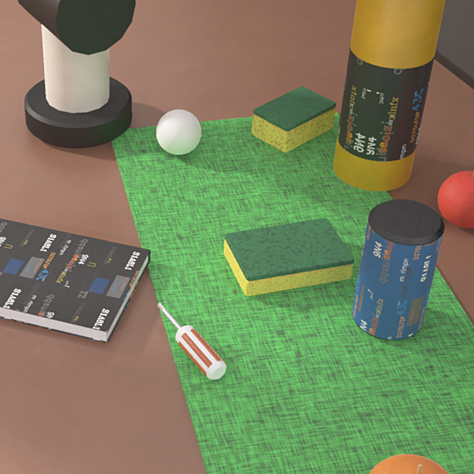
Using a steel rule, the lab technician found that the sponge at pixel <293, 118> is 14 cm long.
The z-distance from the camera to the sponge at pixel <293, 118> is 166 cm.
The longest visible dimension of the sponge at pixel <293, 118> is 14 cm.
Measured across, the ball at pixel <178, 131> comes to 7 cm.
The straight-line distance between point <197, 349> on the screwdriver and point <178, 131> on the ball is 46 cm.
